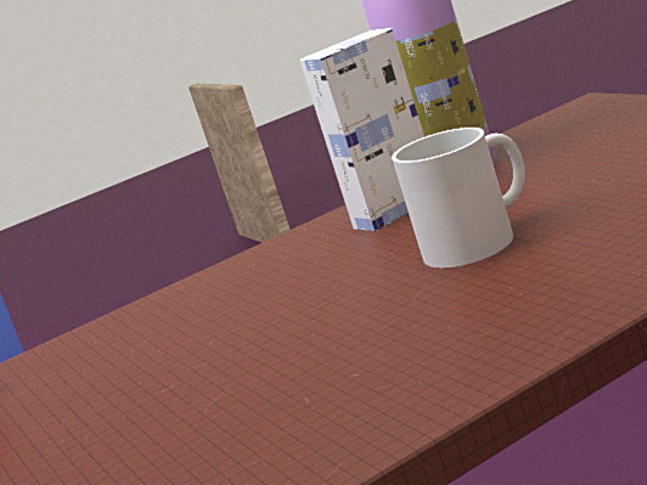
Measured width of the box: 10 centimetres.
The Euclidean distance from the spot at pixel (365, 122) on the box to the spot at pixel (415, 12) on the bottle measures 13.6 centimetres.
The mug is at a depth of 97.7 centimetres.
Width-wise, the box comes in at 10 centimetres.
